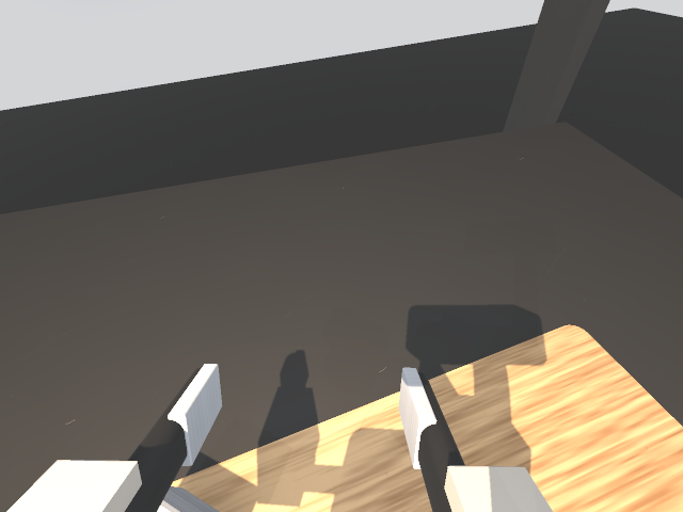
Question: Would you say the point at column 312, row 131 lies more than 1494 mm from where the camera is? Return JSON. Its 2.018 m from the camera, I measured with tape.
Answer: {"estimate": true}

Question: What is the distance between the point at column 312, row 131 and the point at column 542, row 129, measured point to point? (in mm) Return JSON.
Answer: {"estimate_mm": 1896}

